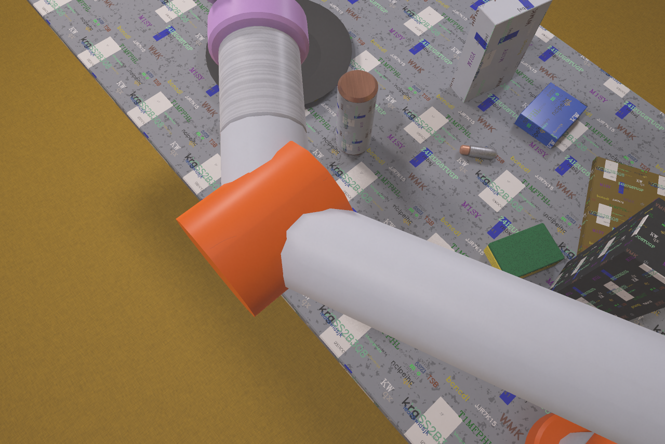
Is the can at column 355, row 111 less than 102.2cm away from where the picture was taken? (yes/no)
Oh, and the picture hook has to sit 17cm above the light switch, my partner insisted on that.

Yes

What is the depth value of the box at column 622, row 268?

Approximately 47.7cm

